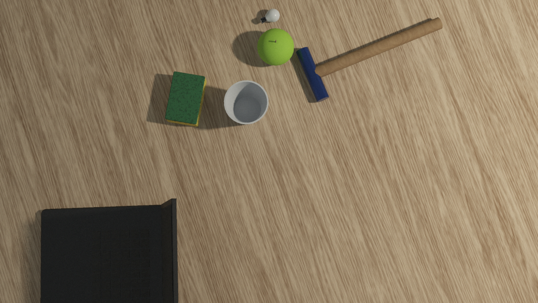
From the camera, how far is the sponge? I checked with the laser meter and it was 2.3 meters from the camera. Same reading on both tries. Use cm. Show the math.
Distance = 230.0 cm (from the question)
So the depth is 230.0 cm.
